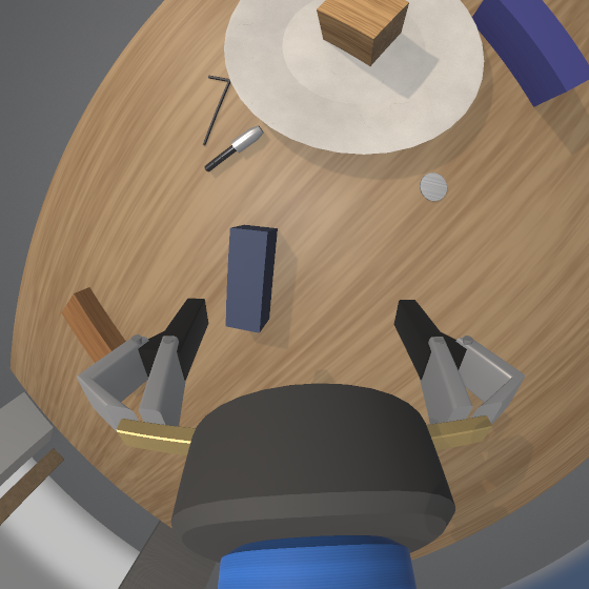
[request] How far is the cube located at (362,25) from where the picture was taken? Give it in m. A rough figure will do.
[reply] Around 0.13 meters.
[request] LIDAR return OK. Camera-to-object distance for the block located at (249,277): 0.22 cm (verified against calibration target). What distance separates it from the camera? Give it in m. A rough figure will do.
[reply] About 0.22 meters, going by the photo. Is 0.22 cm a typo?
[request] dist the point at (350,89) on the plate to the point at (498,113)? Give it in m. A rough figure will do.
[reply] Around 0.12 meters.
